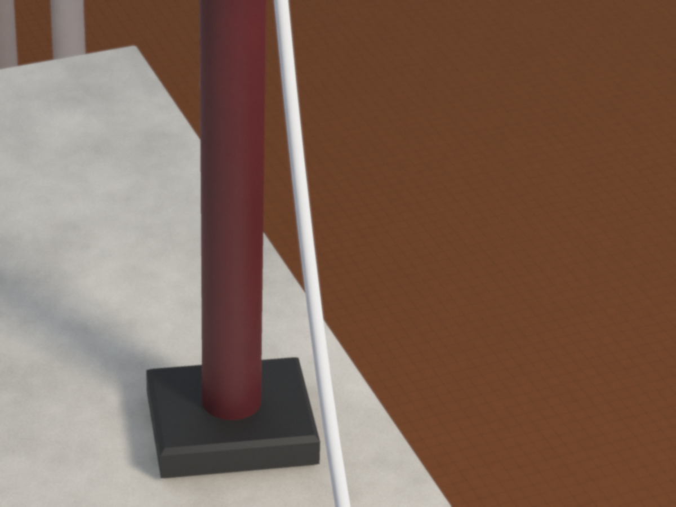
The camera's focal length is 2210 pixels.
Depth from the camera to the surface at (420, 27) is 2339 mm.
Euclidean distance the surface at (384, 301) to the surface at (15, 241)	1099 mm.
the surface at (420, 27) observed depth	2339 mm.
